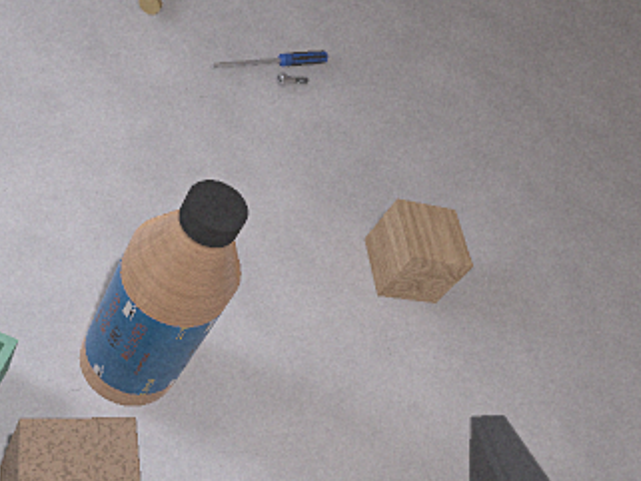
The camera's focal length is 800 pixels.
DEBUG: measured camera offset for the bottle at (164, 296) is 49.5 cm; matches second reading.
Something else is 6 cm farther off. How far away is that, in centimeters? 55.5
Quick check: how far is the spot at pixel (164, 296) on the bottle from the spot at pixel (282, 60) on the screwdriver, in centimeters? 48.4
